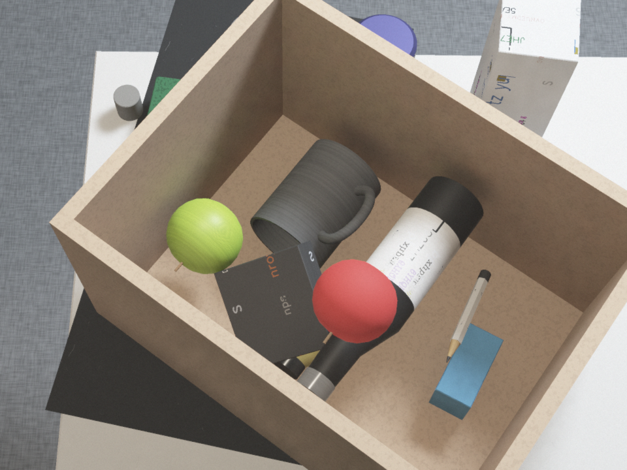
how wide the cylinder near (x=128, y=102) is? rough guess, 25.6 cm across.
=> About 2.7 cm
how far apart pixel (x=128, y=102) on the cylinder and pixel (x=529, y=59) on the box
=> About 41.4 cm
